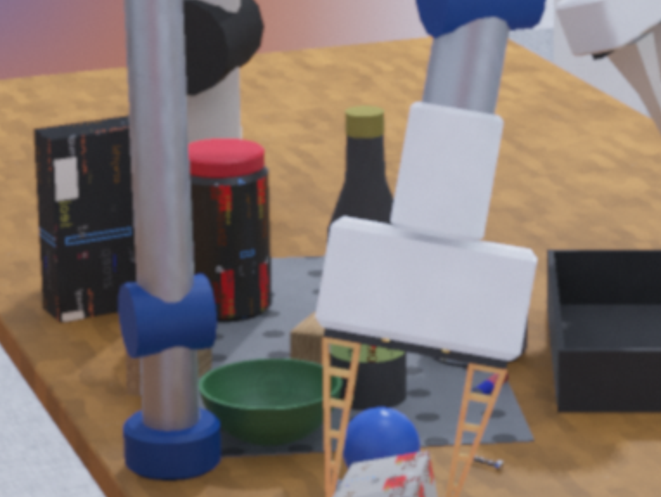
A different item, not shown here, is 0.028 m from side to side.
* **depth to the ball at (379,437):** 1.96 m
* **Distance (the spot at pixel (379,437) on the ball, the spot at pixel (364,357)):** 0.16 m
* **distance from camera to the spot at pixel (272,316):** 2.34 m
